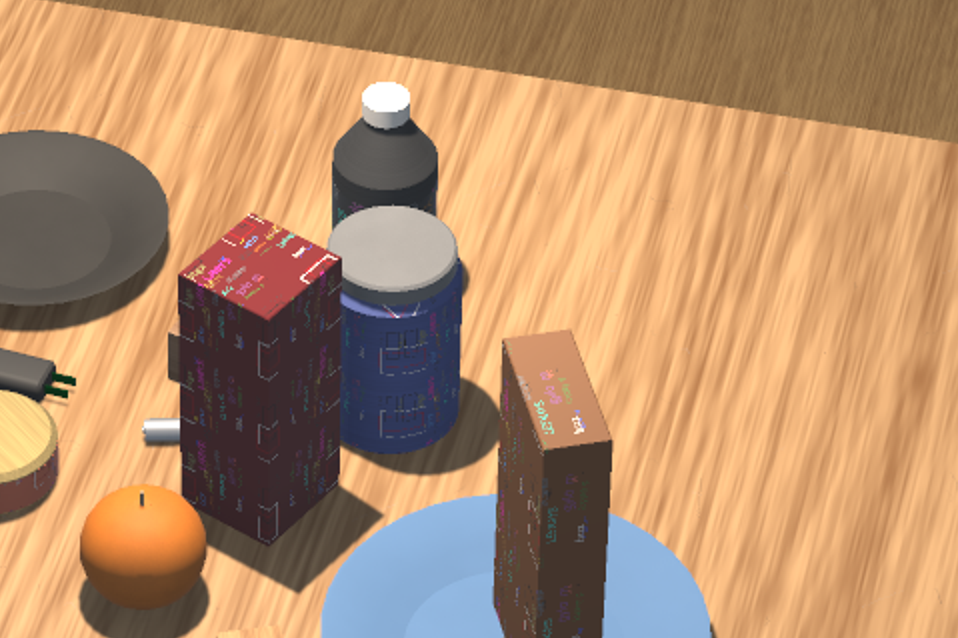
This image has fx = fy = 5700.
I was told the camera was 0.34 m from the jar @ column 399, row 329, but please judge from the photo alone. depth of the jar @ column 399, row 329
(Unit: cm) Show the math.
True size: about 15.4 cm
Endpoints: (391, 207), (409, 451)
Size in the image = sqrt((409 - 391)^2 + (451 - 207)^2) = 245 px
Depth = focal length * true size / size in the image = 5700 * 15.4 / 245 = 358.3 cm
